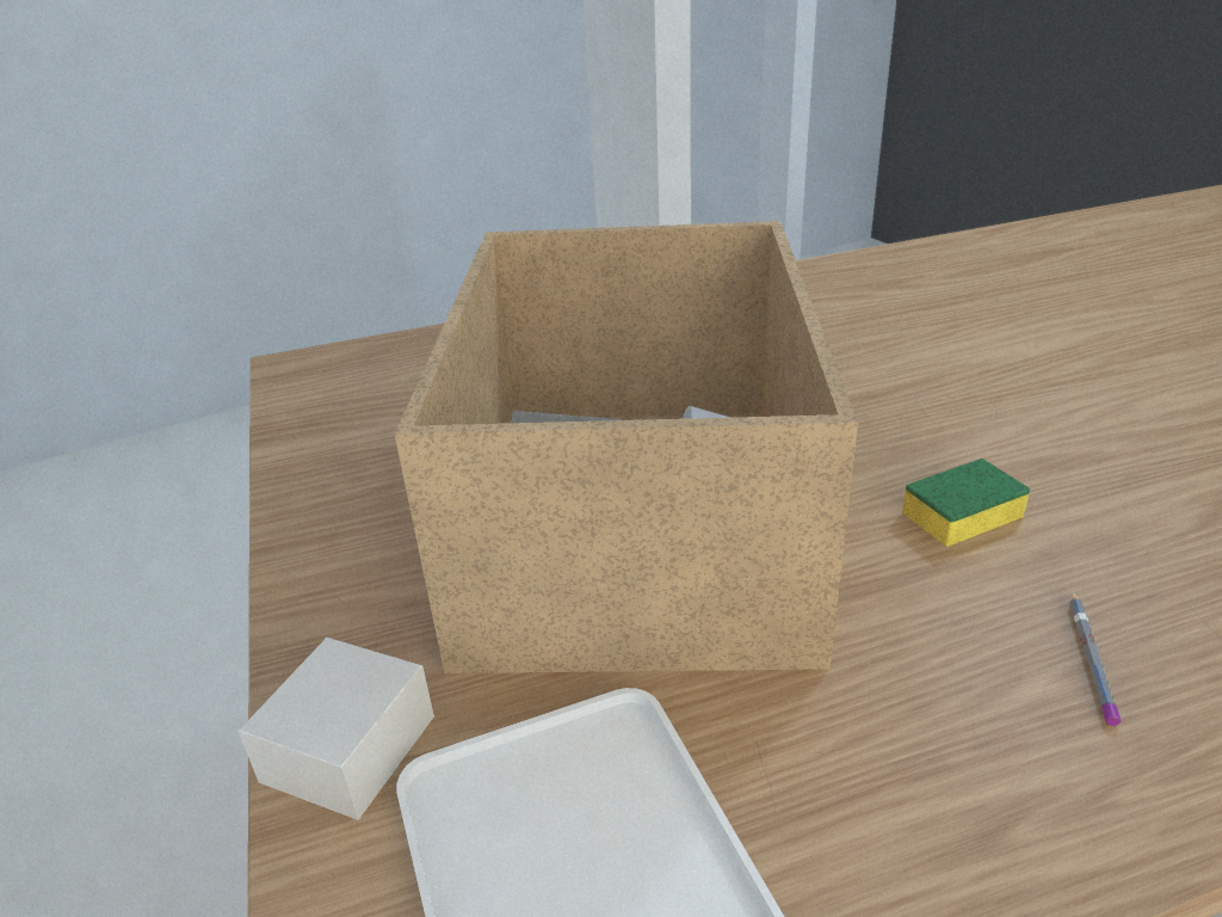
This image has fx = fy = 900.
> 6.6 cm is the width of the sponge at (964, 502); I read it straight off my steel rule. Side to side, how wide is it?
6.6 cm
